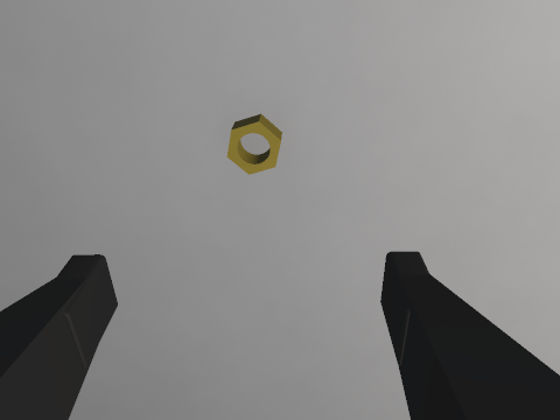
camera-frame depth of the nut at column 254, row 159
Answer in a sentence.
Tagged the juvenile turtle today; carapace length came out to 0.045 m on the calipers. The depth of the nut at column 254, row 159 is 0.232 m.
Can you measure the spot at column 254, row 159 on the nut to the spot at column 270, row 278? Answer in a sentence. Measured point to point, the spot at column 254, row 159 on the nut and the spot at column 270, row 278 are 0.085 m apart.
